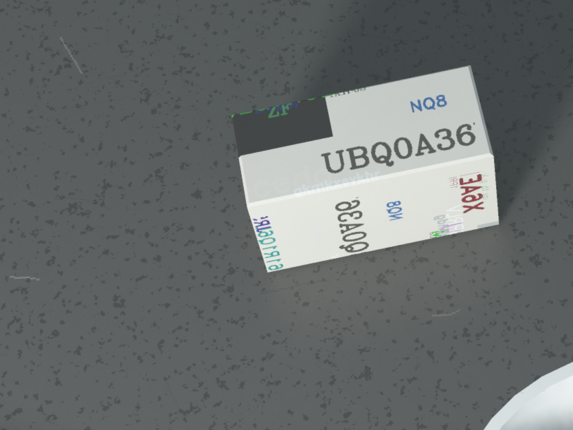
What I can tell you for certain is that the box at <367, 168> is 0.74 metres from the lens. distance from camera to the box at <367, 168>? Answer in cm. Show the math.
Distance from the camera: about 74.0 cm (given)
Answer: 74.0 cm
